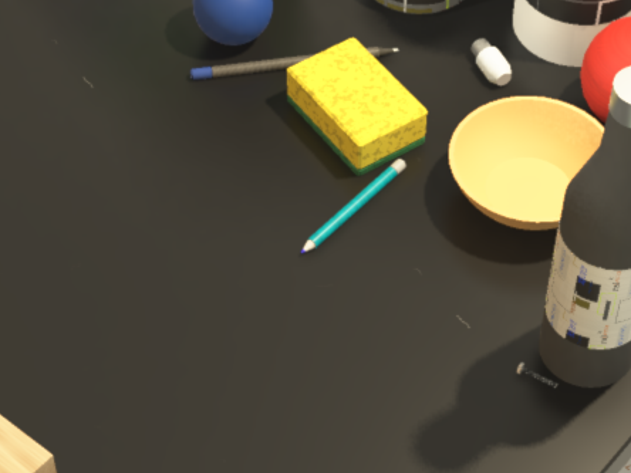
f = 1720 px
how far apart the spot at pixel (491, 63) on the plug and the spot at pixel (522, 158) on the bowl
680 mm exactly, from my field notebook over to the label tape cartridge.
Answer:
~81 mm.
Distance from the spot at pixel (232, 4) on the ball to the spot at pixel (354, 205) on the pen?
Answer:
~175 mm.
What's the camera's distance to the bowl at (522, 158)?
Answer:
~1166 mm.
